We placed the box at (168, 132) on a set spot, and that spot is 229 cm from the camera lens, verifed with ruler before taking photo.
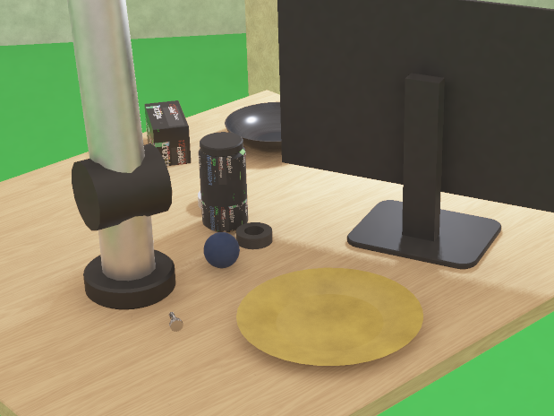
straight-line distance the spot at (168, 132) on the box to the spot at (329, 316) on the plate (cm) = 62
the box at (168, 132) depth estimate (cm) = 229
